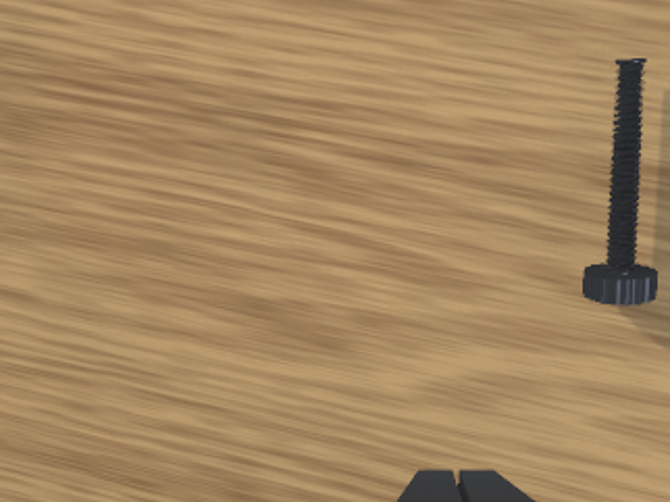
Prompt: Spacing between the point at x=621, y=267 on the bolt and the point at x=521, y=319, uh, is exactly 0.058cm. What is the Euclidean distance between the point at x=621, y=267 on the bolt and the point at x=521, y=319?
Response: About 2.2cm, going by the photo. Is 0.058cm a typo?

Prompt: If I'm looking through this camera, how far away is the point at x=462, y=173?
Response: 14cm

